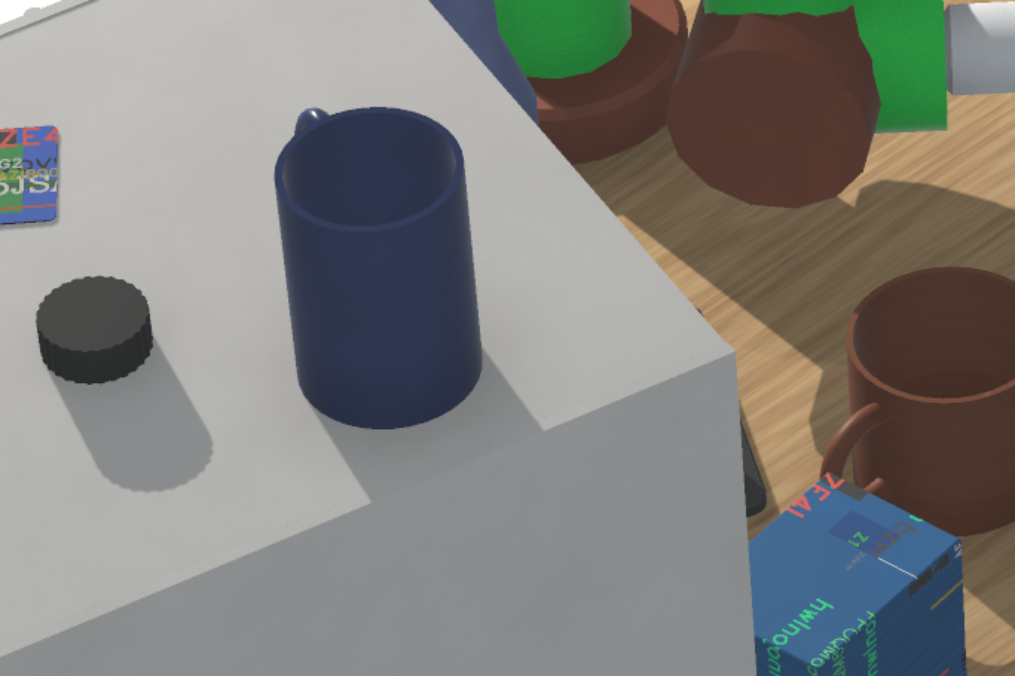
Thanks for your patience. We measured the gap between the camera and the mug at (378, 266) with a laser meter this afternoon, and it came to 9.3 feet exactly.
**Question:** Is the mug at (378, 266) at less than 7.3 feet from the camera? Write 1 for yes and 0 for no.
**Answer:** 0

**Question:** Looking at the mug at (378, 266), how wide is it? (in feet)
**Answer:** 0.2

